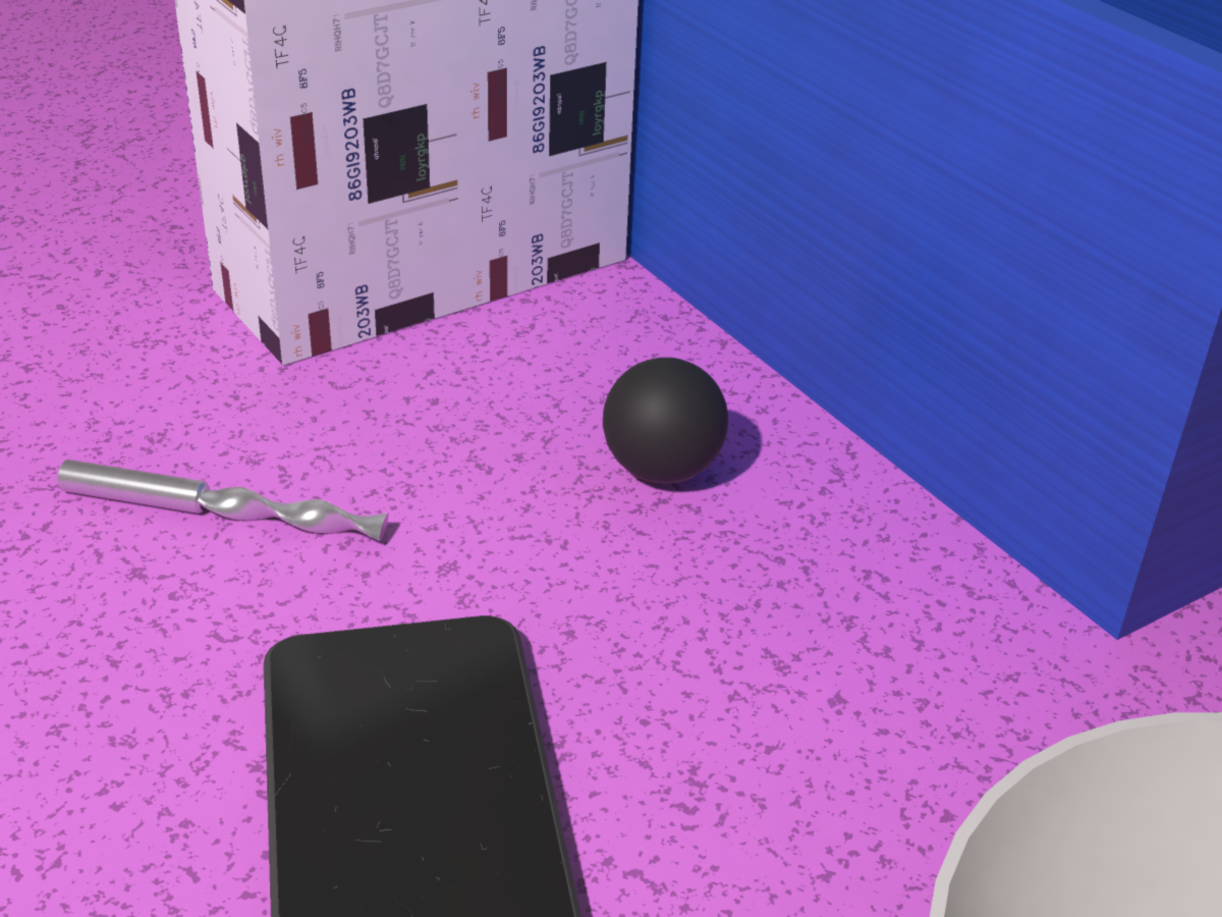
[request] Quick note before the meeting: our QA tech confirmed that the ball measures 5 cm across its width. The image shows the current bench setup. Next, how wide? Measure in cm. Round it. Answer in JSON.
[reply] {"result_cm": 5}
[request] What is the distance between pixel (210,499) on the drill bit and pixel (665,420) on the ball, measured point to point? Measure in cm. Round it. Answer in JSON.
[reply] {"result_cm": 18}
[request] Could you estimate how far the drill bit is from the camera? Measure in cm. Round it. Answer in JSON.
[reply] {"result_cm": 61}
